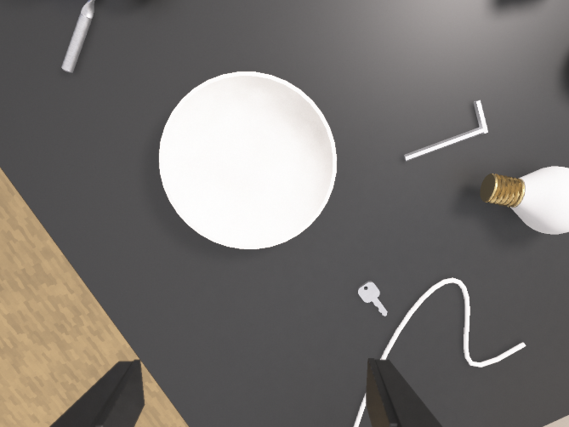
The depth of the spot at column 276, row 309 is 0.42 m.
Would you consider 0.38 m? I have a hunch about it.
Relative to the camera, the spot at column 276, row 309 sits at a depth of 0.42 m.
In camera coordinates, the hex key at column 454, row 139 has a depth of 0.38 m.
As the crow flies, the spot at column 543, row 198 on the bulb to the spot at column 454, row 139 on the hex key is 0.09 m.
